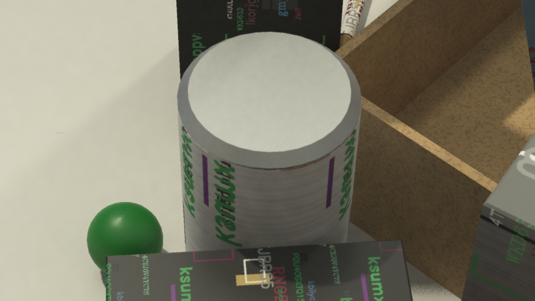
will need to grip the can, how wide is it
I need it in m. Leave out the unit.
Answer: 0.064
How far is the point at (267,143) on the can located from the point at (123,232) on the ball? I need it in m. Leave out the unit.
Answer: 0.112
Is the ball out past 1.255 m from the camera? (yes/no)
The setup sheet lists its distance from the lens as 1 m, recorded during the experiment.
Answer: No
